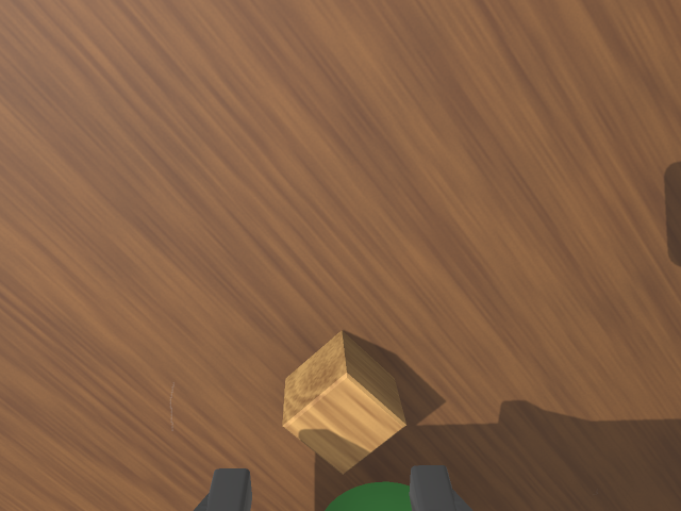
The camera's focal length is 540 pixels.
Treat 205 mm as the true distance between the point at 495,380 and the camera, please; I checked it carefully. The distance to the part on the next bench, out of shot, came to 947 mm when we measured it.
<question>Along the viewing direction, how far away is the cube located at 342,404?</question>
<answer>about 171 mm</answer>
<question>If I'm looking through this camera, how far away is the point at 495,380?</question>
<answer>205 mm</answer>
